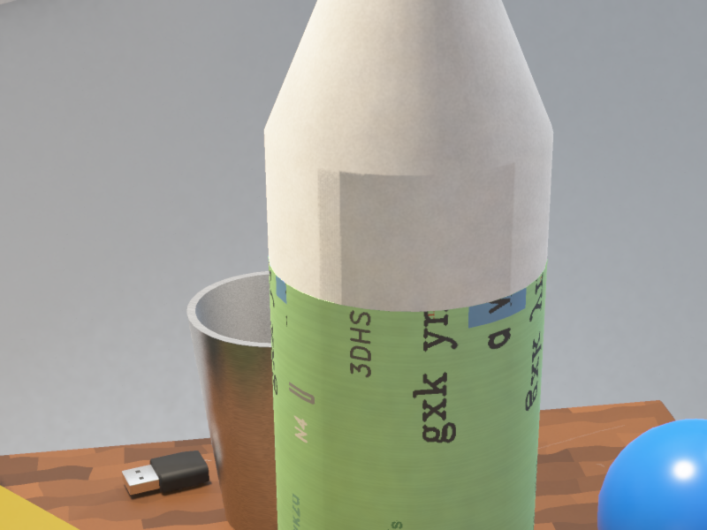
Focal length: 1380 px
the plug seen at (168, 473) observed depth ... 21.4 in.
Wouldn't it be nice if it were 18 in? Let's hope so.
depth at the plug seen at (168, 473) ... 21.4 in.
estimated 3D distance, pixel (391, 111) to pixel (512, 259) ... 2 in.
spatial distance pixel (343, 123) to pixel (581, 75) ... 127.8 in.
